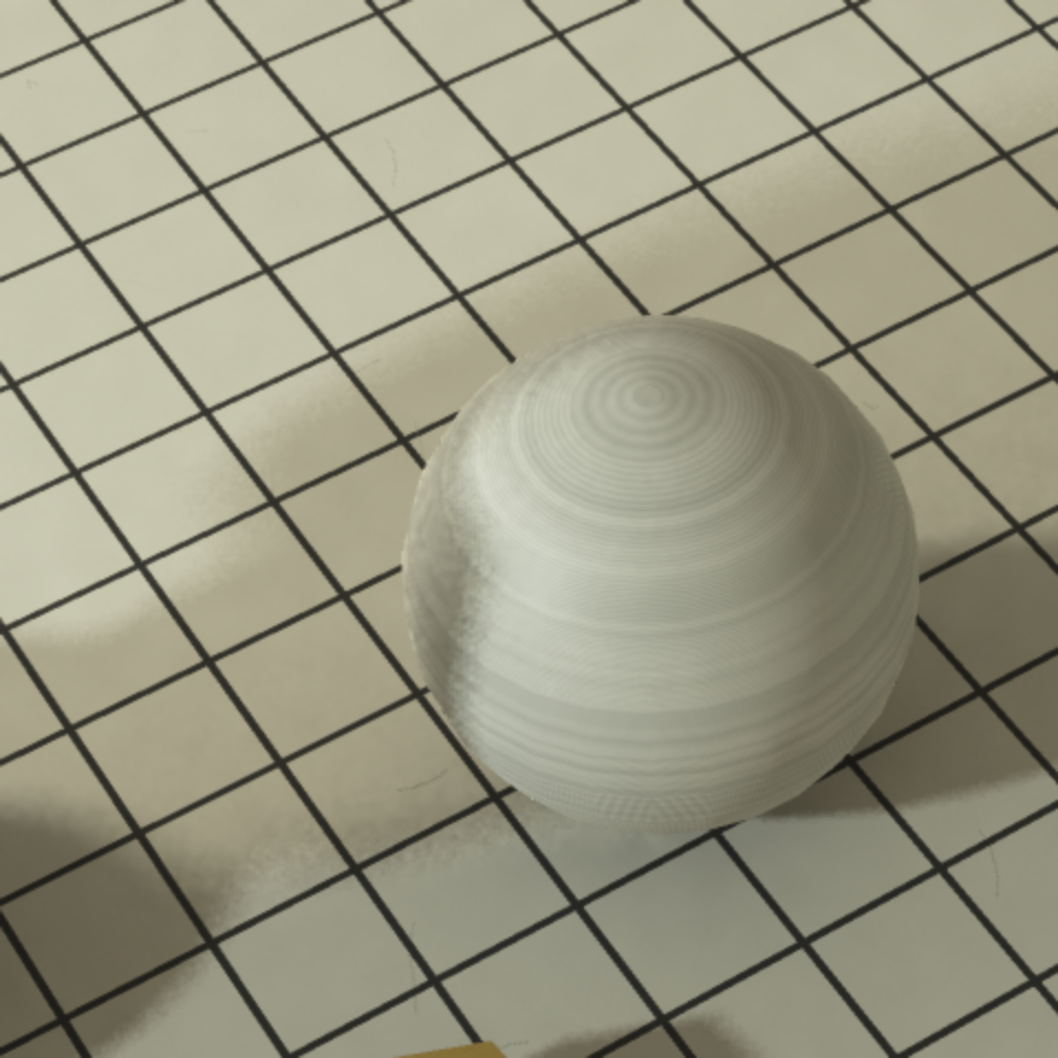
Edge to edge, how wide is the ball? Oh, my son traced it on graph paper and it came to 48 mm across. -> 48 mm
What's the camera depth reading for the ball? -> 330 mm
